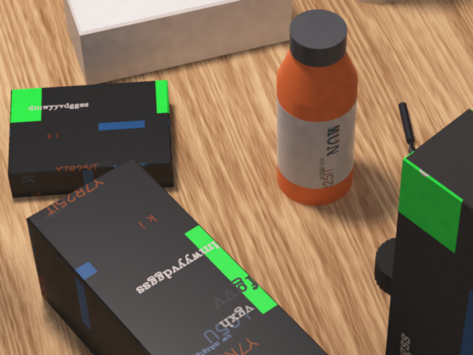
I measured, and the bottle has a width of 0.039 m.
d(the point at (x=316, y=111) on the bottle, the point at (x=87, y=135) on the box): 0.133 m.
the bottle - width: 0.039 m.
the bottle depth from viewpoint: 0.729 m.
